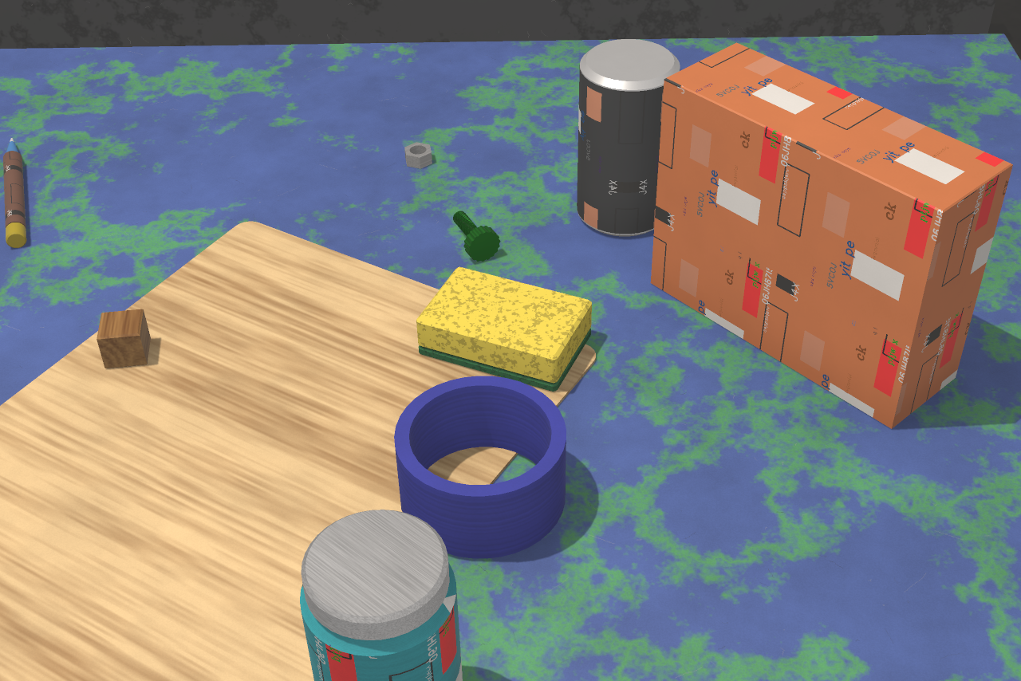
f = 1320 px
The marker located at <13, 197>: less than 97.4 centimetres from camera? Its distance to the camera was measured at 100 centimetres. nope
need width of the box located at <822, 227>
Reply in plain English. The box located at <822, 227> has a width of 21.6 centimetres.
